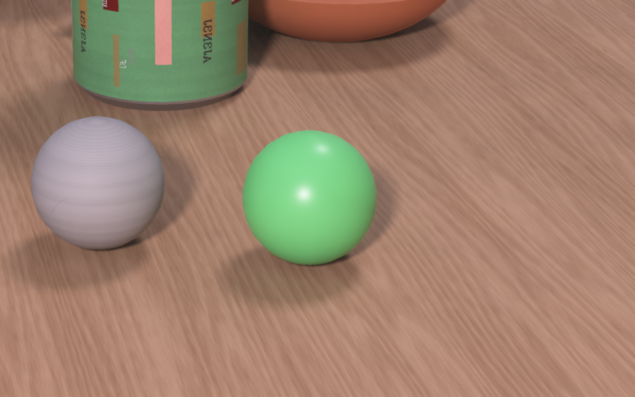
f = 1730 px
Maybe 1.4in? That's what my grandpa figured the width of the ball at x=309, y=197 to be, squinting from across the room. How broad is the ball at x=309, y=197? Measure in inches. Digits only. 1.5
